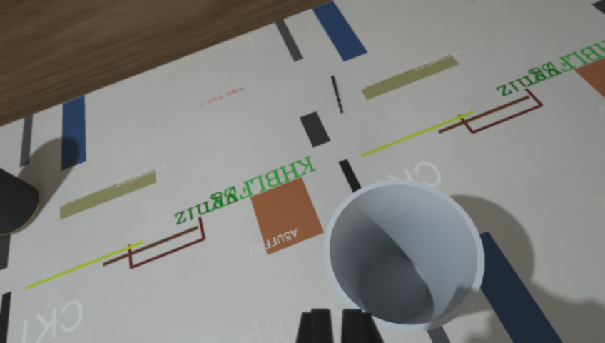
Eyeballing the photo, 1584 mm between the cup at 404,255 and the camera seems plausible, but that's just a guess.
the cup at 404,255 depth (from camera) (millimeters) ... 265
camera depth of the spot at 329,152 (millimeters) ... 329
